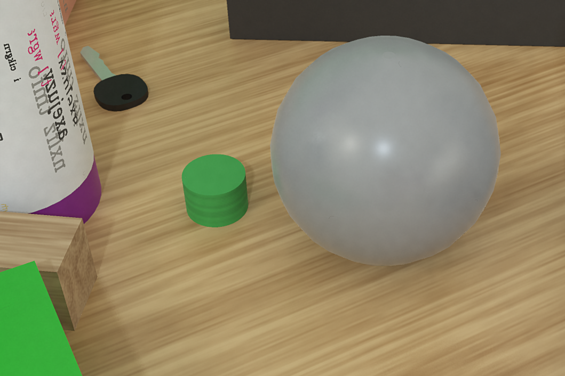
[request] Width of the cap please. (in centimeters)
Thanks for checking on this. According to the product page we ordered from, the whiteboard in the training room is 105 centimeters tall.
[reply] 2 centimetres.
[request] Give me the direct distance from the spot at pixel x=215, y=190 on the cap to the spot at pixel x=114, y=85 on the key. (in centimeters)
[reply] 8.7 centimetres.
